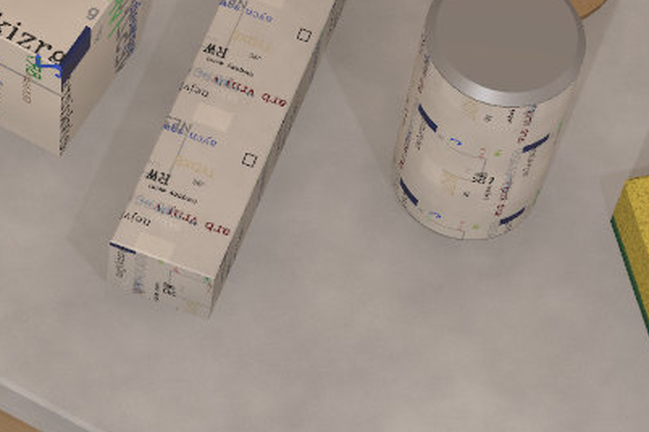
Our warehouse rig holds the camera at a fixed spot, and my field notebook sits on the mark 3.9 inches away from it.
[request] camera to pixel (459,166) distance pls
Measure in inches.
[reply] 45 inches
